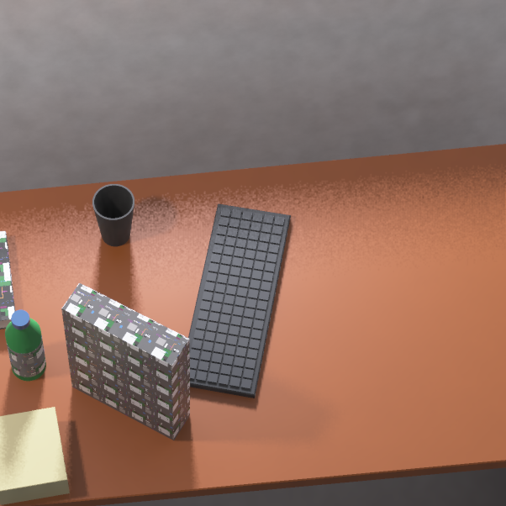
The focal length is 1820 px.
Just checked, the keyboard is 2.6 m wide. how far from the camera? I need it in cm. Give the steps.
2.6 m can't be right, so I'll go by the picture.
Actual size ≈ 12.8 cm
Edges: (198, 292), (272, 307)
Apparent size = √((272 - 198)² + (307 - 292)²) = 76 px
Distance = focal length · actual size / apparent size = 1820 · 12.8 / 76 = 306.5 cm
